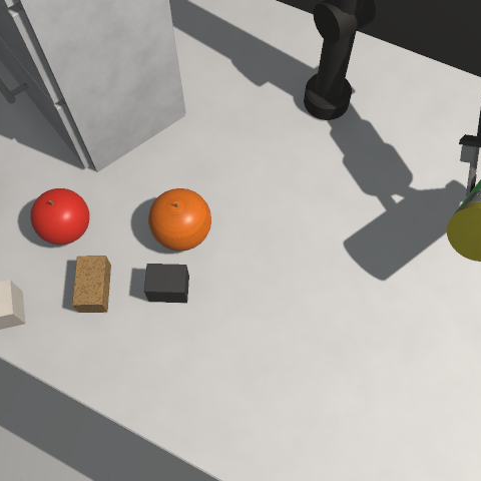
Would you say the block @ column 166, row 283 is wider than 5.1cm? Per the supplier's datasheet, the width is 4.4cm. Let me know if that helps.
Nope.
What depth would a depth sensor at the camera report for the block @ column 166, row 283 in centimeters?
59.6cm.
